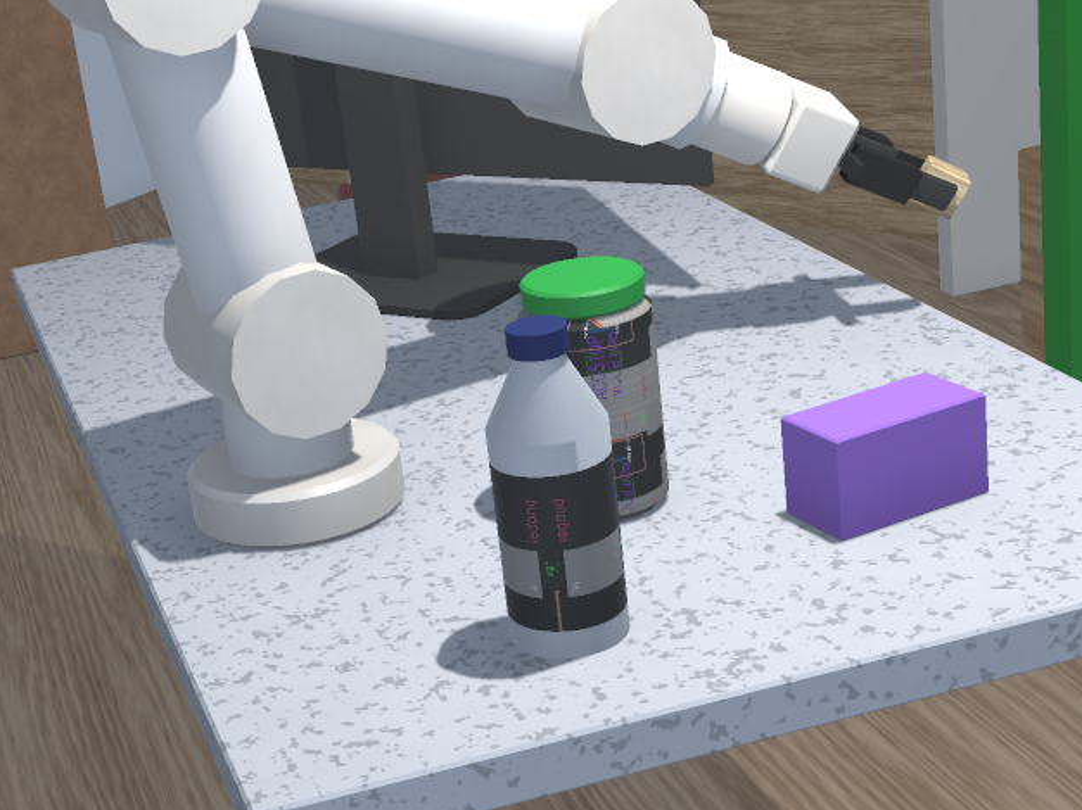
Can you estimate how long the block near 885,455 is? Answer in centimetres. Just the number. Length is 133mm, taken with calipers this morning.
13.3
